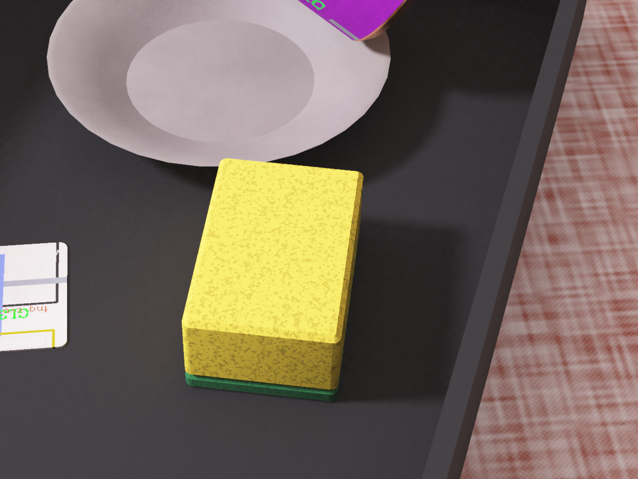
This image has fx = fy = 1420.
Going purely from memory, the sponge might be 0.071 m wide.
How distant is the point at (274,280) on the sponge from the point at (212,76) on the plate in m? About 0.157 m.
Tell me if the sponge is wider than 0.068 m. nope
